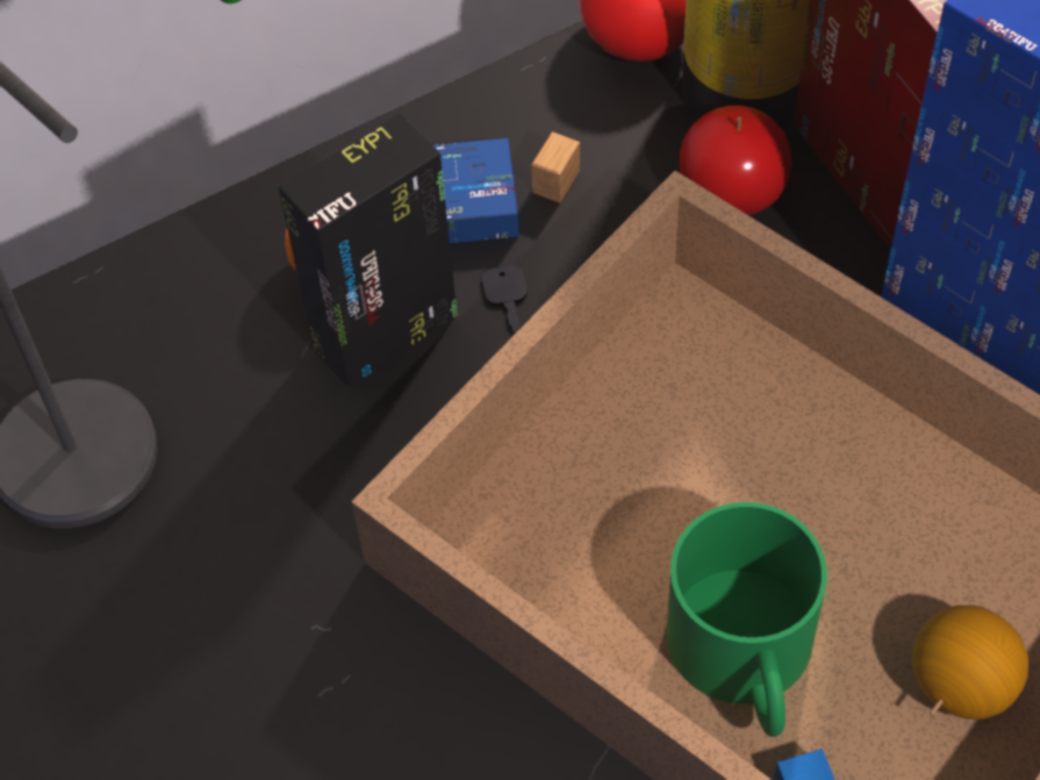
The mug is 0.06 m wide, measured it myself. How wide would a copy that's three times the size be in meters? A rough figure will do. 0.18 m
